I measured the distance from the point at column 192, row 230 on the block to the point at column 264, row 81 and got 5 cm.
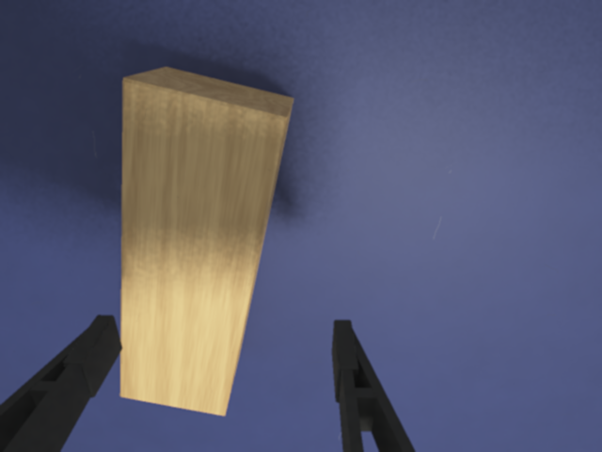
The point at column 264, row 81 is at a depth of 11.6 cm.
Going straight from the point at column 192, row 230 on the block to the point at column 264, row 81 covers 5 cm.
